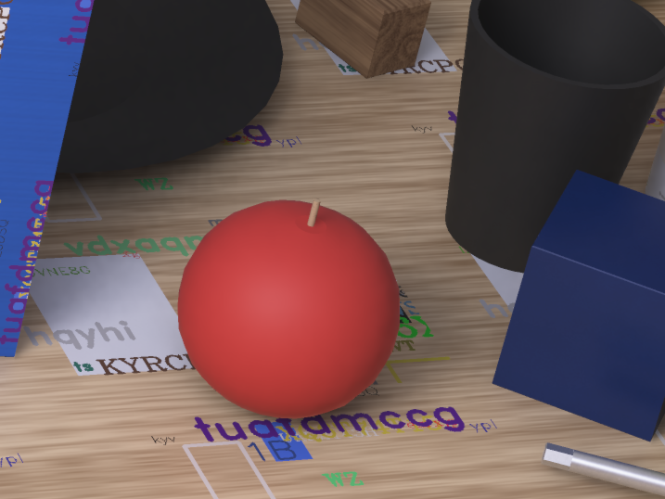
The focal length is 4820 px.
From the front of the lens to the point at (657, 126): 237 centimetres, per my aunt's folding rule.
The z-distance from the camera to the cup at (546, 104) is 217 centimetres.
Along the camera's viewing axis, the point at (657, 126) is 237 centimetres out.
